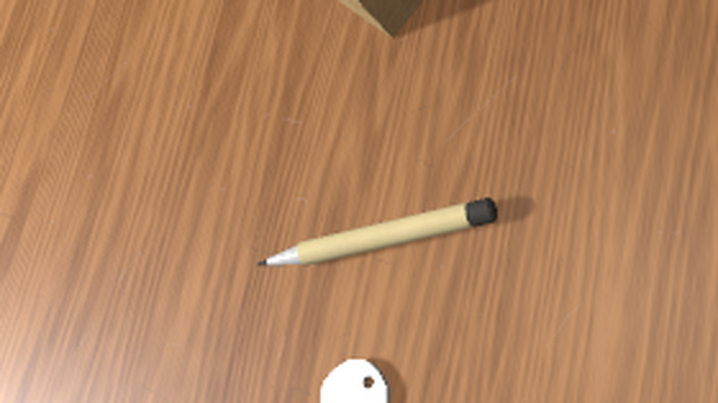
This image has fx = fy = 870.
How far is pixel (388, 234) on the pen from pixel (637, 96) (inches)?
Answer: 3.7 inches
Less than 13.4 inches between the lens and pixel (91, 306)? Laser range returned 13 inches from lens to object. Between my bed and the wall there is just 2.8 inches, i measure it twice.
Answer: yes
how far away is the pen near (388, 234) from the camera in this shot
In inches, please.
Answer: 10.8 inches
